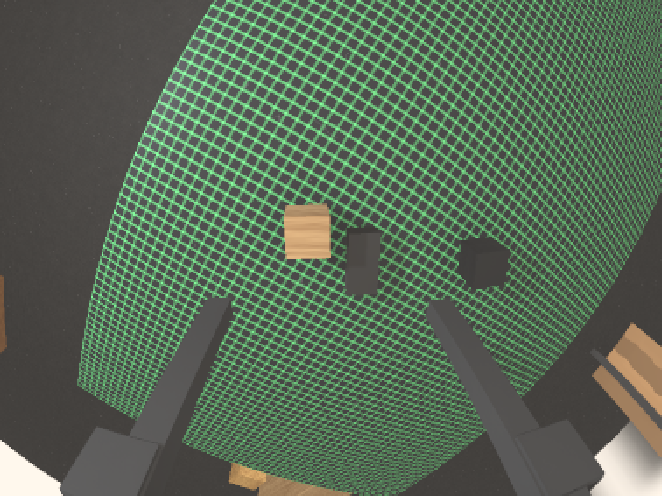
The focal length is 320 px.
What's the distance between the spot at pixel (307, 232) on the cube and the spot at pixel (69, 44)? 139.3 cm
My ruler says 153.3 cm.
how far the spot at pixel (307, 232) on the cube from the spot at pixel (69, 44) 153.3 cm
